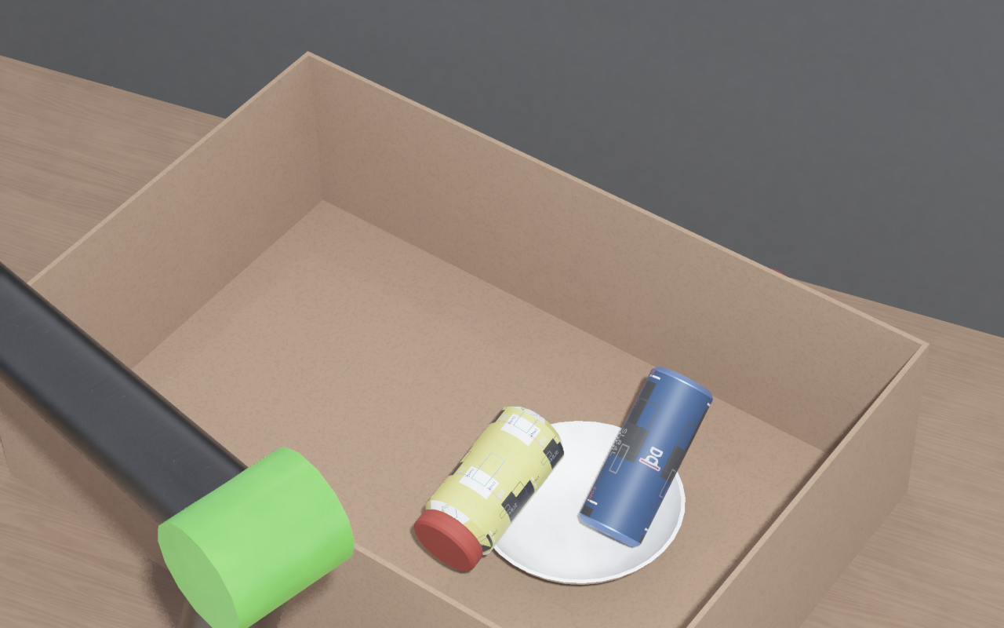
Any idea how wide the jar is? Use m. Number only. 0.06
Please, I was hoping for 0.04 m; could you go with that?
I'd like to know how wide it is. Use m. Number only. 0.06
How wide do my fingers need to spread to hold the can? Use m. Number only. 0.05
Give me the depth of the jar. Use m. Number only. 1.8
